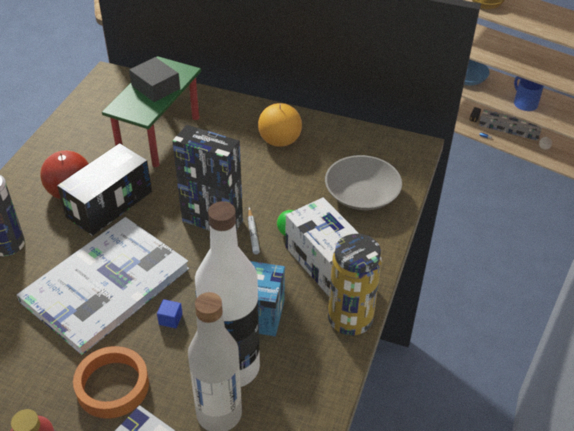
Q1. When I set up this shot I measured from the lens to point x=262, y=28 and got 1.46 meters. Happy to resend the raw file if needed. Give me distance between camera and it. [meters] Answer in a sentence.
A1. The camera sees point x=262, y=28 at a depth of 1.46 meters.

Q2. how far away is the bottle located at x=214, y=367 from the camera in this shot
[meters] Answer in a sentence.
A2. The bottle located at x=214, y=367 sits 0.909 meters from the camera.

